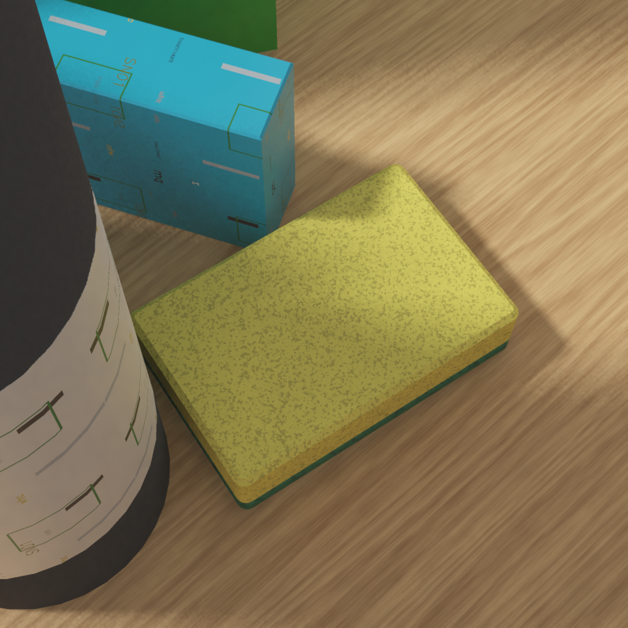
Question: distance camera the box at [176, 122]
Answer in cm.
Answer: 37cm

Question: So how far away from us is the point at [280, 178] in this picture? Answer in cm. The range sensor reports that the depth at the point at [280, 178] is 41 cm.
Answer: 41cm

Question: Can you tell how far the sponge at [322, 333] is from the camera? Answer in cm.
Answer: 38.7cm

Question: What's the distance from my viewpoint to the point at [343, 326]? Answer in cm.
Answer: 38.8cm

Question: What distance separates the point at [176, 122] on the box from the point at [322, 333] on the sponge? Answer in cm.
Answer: 8cm

